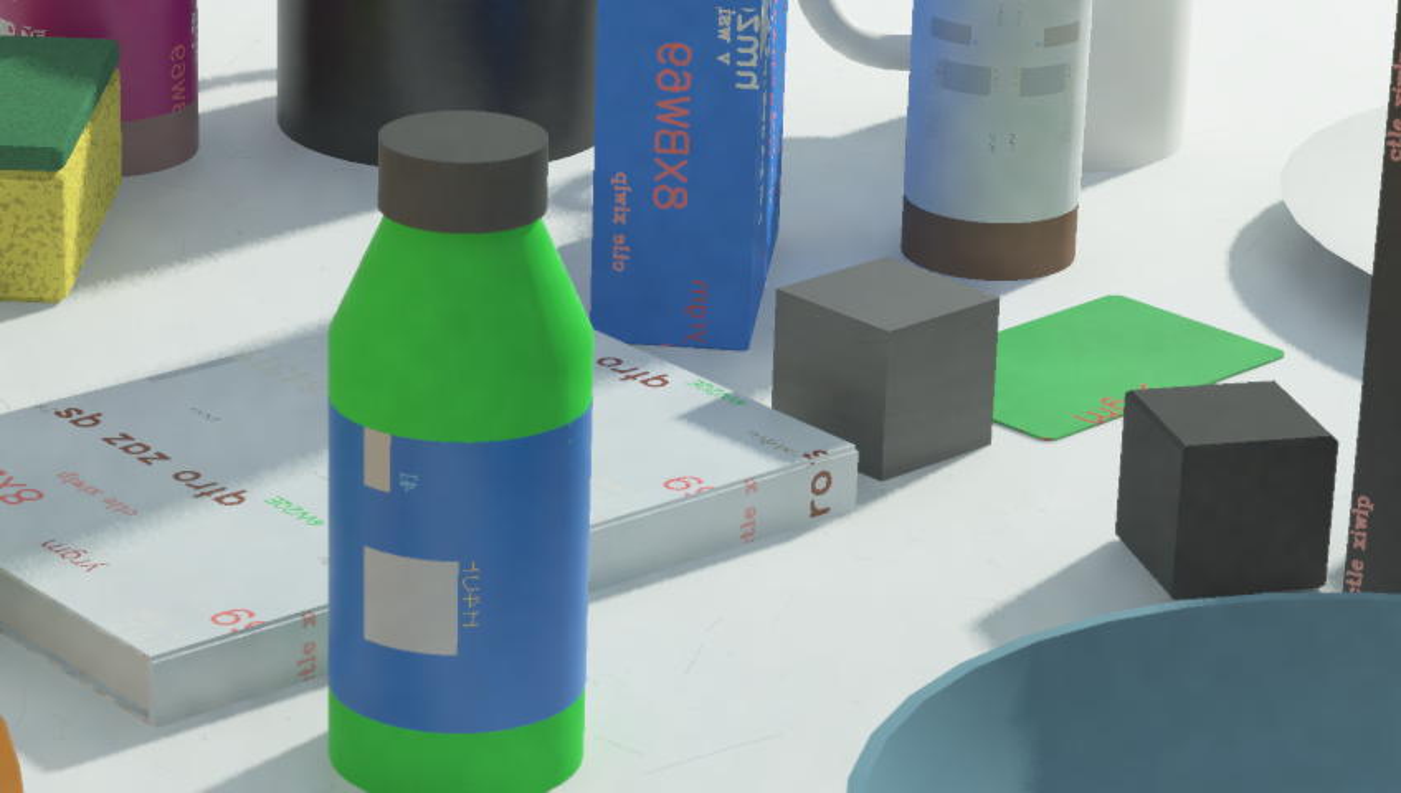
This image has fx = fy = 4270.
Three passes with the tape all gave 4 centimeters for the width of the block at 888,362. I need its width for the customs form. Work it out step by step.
True size ≈ 4.0 cm (as stated)
Answer: 4.0 cm
